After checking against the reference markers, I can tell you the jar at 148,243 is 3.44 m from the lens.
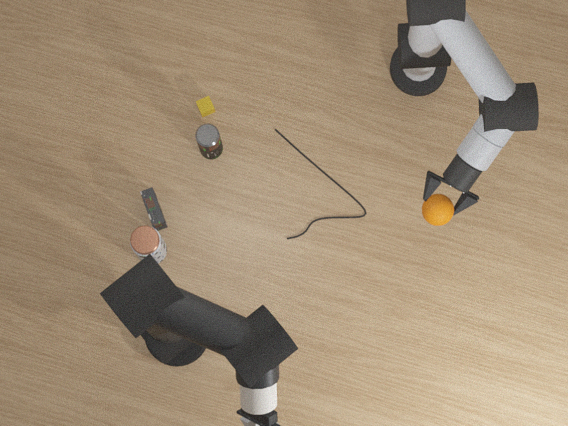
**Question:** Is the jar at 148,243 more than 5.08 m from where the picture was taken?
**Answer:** Nope

